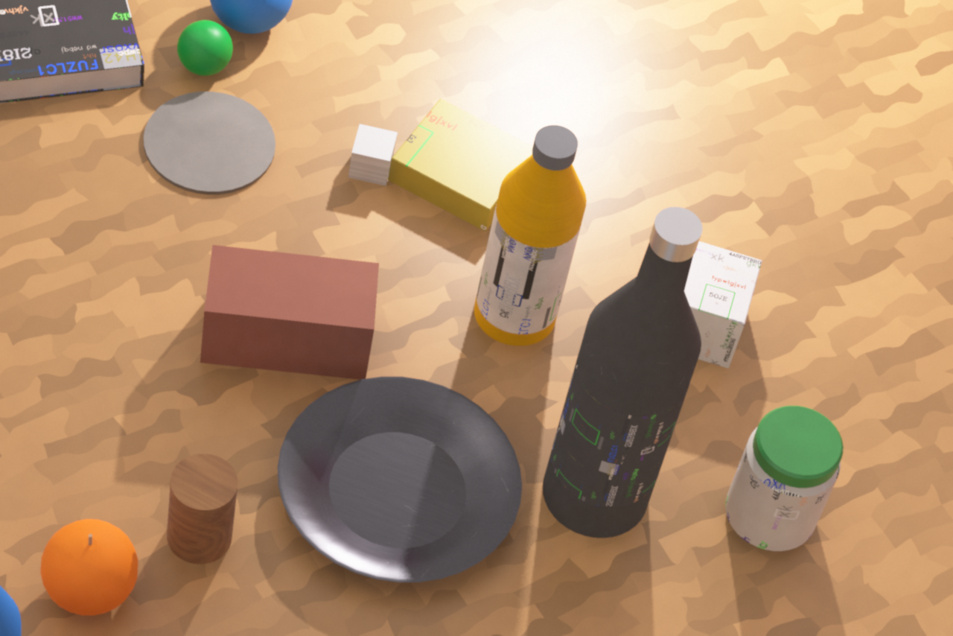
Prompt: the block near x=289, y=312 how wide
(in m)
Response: 0.12 m

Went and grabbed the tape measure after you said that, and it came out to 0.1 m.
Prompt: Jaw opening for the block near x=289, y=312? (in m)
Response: 0.1 m

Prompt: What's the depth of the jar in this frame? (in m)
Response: 1.47 m

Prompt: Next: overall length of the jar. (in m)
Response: 0.09 m

